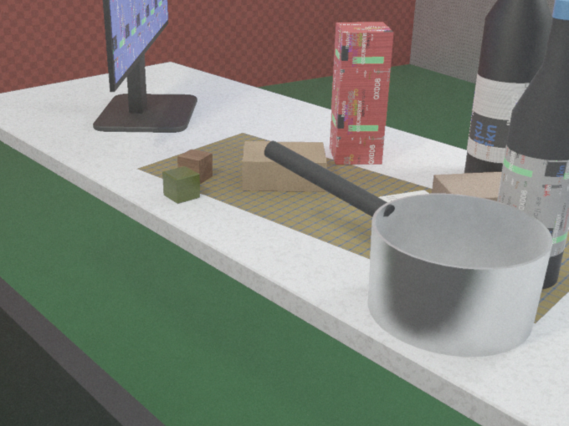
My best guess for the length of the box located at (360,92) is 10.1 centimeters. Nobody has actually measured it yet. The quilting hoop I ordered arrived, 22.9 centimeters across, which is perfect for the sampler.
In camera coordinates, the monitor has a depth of 117.3 centimeters.
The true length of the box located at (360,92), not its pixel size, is 21.4 centimeters.
